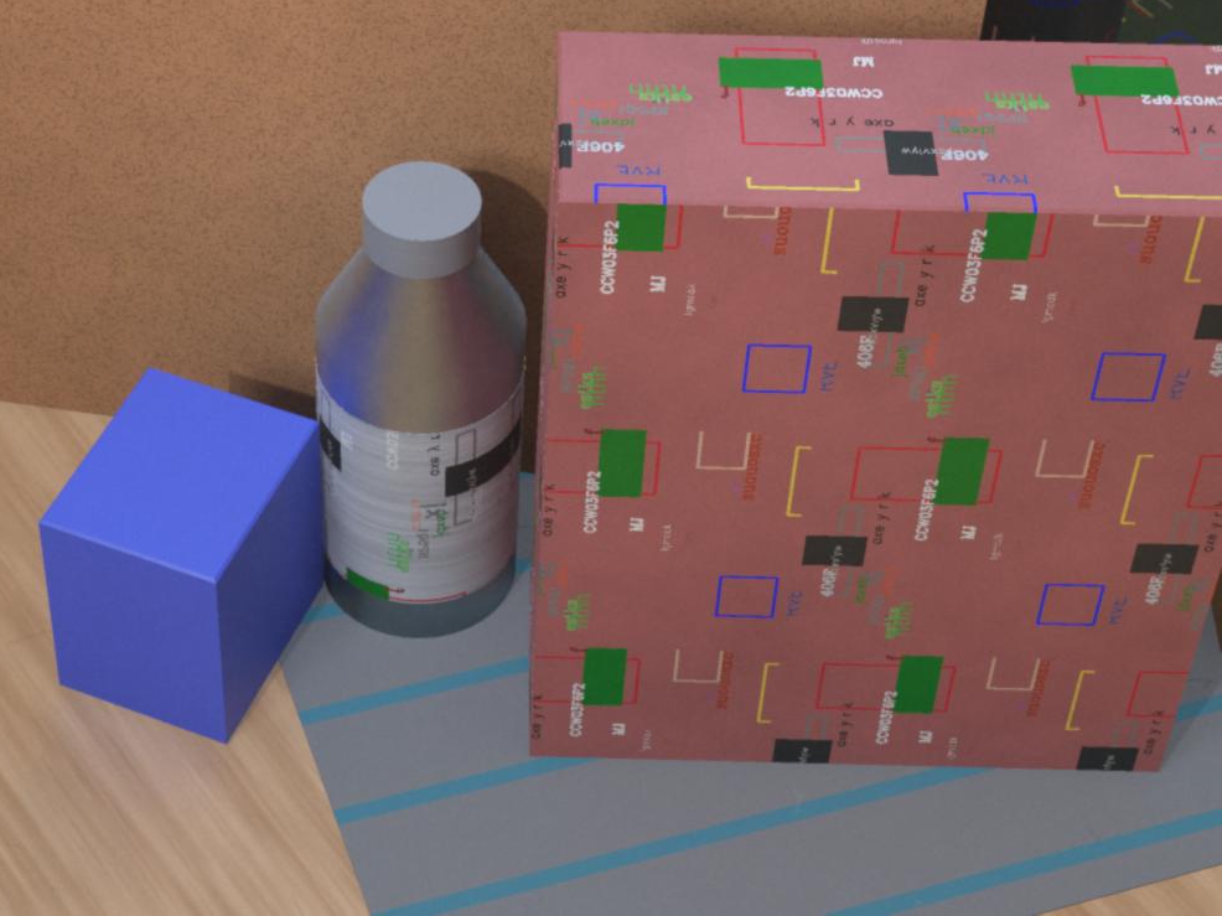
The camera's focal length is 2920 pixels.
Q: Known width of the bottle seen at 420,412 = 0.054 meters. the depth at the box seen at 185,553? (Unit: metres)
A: 0.744
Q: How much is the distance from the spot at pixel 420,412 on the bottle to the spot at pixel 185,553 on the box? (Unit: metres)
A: 0.07
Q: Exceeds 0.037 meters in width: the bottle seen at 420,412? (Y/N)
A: Y.
